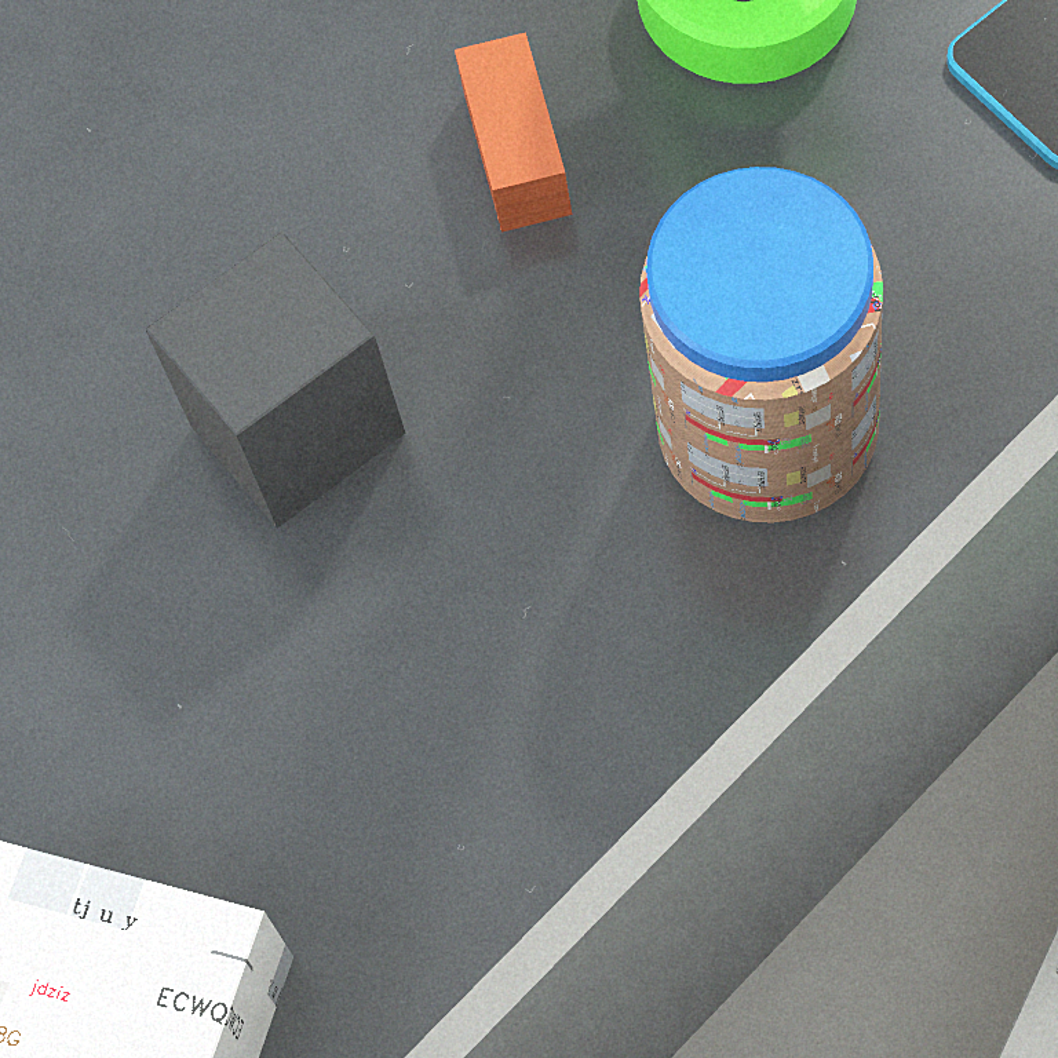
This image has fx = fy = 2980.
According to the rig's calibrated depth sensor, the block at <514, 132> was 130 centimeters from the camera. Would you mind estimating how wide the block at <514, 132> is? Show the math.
Distance = 130.0 cm (your figure)
Endpoints: (477, 142), (550, 122)
Size in the image = √((550 − 477)² + (142 − 122)²) = 76 px
Real size = distance × size in the image / focal length = 130.0 × 76 / 2980 = 3.3 cm
